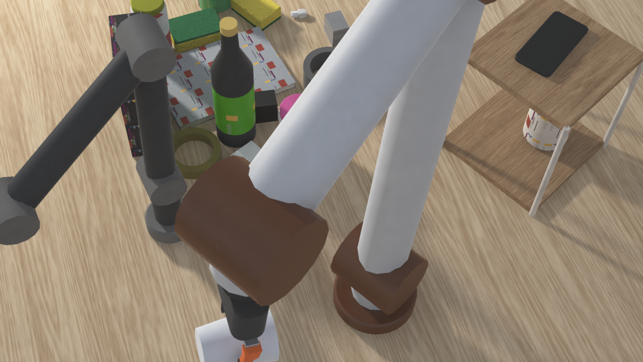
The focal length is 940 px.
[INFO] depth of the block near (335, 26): 1.92 metres
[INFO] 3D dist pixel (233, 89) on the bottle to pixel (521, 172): 0.56 metres
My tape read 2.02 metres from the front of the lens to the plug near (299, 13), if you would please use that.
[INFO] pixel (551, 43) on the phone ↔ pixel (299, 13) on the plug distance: 0.6 metres
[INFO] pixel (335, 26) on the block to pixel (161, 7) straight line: 0.37 metres
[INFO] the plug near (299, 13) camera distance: 2.02 metres
